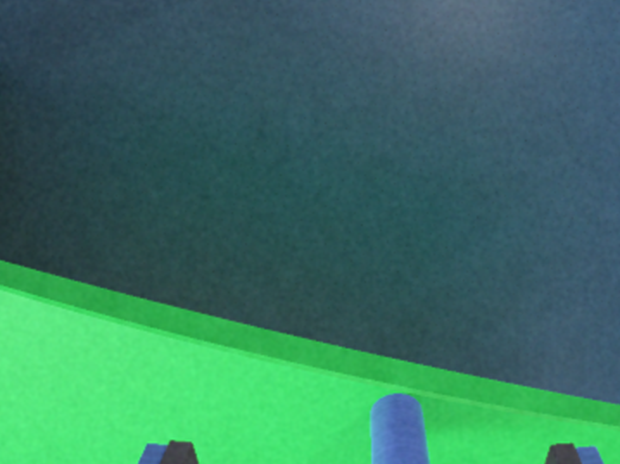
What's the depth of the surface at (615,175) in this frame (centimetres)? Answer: Somewhere near 102.3 cm.
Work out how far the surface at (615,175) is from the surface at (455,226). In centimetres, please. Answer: Around 40.5 cm.
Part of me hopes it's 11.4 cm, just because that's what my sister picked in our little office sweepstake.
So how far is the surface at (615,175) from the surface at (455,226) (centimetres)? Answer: approx 40.5 cm
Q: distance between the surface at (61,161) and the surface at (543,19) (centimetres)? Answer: About 113 cm, straight-line.
